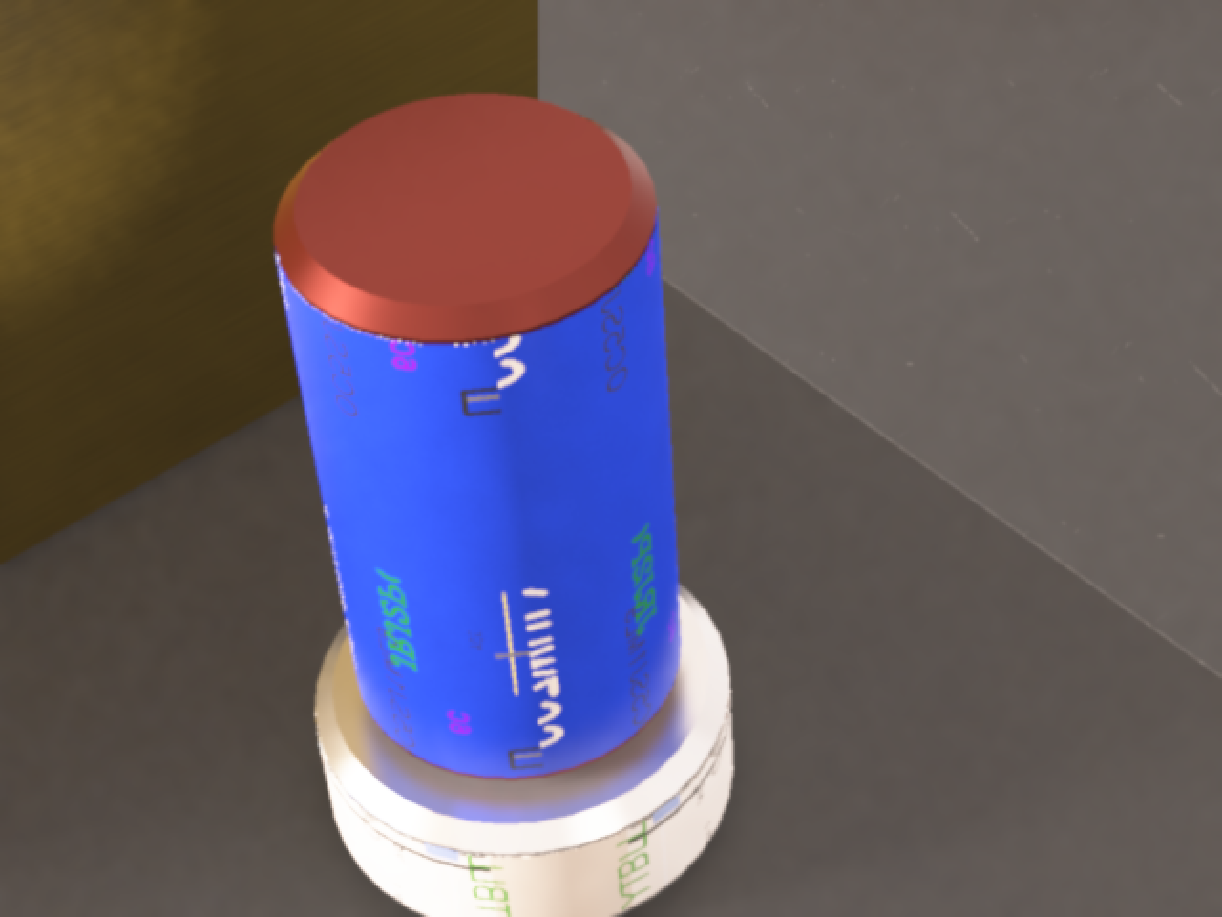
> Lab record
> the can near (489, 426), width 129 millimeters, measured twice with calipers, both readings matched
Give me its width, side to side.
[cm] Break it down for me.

Physical span = 12.9 cm (as stated)
No estimate is needed, so the answer is 12.9 cm.
